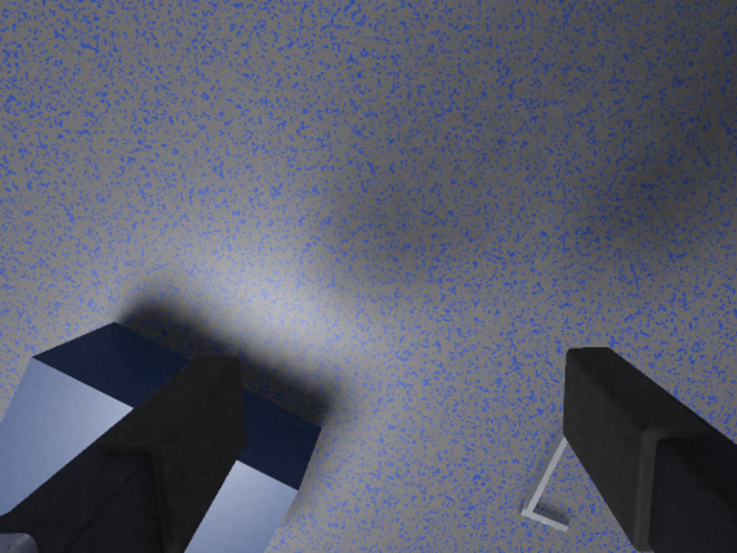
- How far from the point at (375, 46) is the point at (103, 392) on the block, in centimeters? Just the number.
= 12.9
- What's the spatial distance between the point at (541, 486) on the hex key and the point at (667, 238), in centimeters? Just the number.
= 9.6
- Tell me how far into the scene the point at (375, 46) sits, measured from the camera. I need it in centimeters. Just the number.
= 16.3
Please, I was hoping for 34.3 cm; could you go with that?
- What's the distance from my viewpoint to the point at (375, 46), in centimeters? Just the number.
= 16.3
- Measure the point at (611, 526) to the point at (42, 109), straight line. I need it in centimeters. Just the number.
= 24.4
